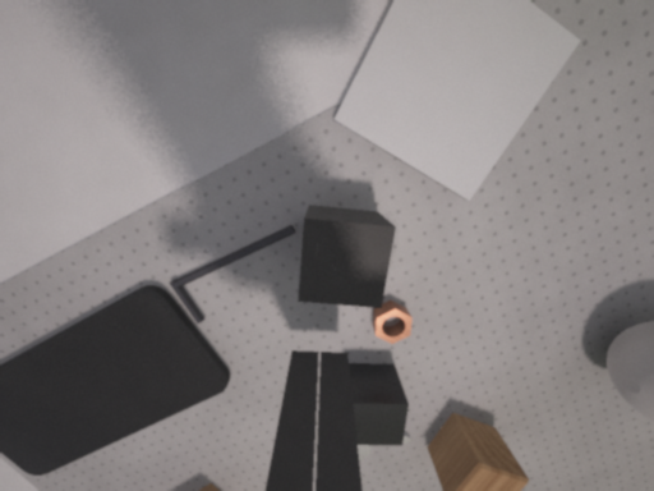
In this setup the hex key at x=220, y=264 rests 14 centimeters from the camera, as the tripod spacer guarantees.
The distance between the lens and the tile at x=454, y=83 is 12 centimeters.
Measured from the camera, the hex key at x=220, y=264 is 14 centimeters away.
